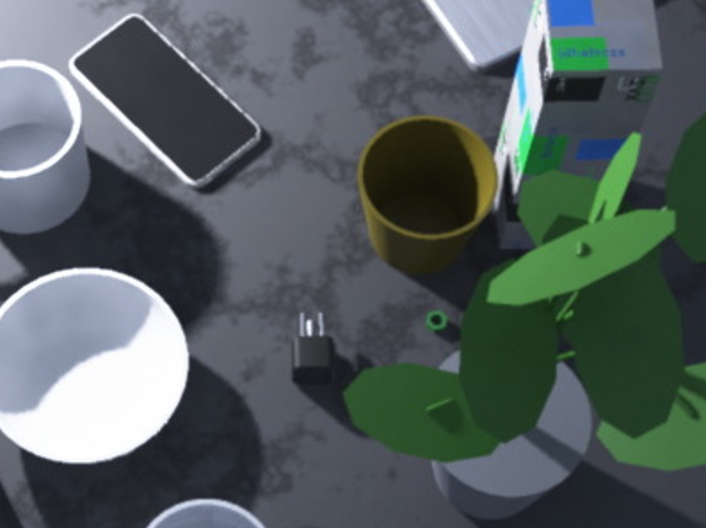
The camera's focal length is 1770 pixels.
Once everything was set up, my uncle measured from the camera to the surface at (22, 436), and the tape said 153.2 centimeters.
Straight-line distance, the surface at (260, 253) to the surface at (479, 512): 32.3 centimeters.
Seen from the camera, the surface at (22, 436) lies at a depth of 153.2 centimeters.
